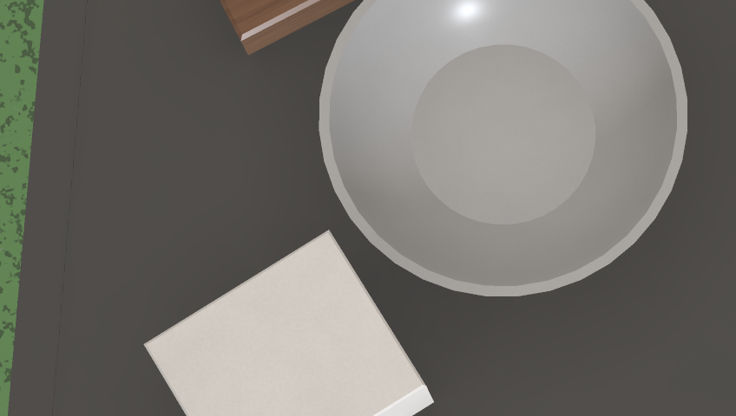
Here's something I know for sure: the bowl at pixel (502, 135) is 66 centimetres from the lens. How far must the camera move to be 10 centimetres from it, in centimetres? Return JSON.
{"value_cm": 56}

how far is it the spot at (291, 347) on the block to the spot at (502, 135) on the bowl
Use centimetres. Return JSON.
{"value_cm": 10.5}

